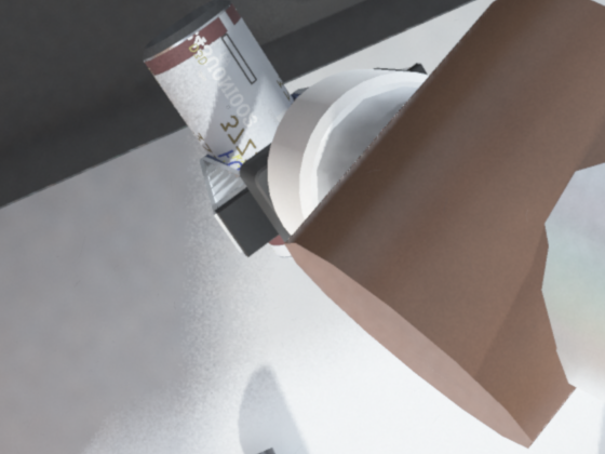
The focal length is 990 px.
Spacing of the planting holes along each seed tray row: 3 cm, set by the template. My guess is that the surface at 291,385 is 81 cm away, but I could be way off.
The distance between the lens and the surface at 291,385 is 64 cm.
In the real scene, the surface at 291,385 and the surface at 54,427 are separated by 15 cm, point to point.
